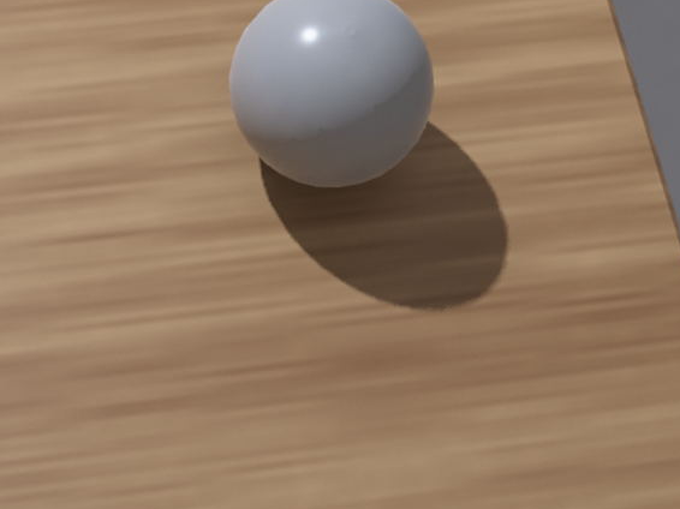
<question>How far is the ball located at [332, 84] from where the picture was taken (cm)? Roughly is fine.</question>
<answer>83cm</answer>
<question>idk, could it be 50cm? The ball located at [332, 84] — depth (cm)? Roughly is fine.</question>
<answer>83cm</answer>
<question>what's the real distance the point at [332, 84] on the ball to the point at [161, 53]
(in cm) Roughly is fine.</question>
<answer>6cm</answer>
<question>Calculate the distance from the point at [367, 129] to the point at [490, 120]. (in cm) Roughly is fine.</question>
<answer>5cm</answer>
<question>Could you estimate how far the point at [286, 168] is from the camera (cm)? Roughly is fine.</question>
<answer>84cm</answer>
